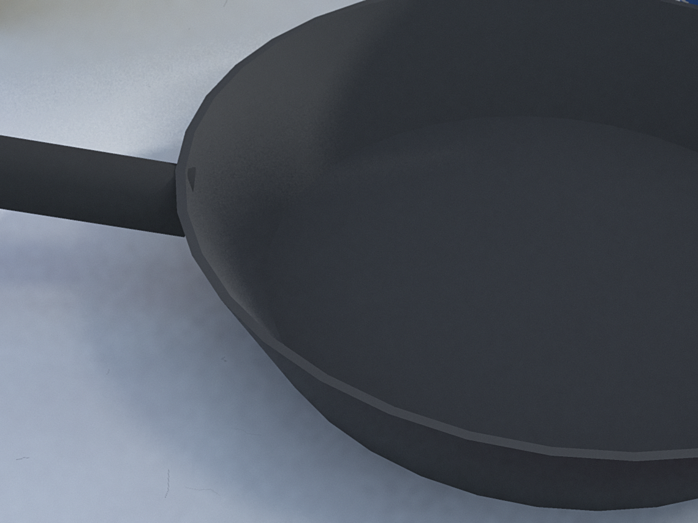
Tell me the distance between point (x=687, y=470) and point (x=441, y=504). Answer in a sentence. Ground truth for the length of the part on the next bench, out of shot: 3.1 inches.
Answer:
It comes to 2.8 inches.
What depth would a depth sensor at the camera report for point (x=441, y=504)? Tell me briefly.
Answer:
16.9 inches or so.
